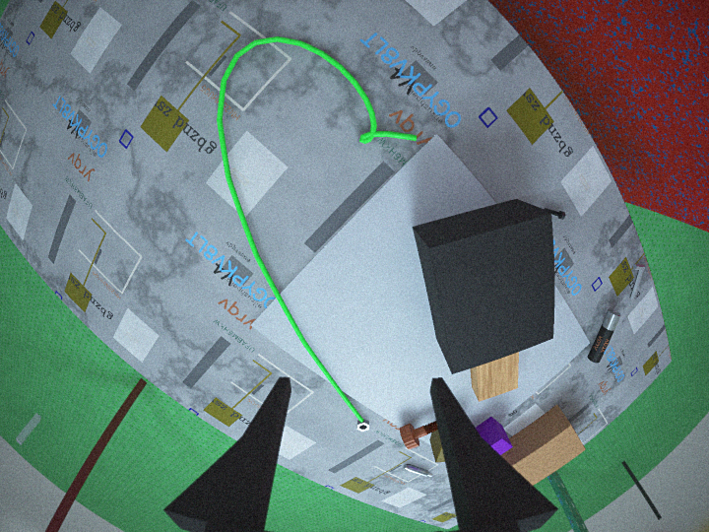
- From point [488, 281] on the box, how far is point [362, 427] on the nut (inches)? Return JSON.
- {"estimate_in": 8.8}
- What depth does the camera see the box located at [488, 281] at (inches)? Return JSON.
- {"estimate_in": 8.5}
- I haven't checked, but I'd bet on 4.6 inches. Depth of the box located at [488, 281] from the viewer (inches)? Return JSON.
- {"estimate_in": 8.5}
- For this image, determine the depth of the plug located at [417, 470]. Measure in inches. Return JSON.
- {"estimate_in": 14.4}
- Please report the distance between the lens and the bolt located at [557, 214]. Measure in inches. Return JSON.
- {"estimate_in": 9.9}
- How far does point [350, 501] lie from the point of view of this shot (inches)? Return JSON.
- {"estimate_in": 67.8}
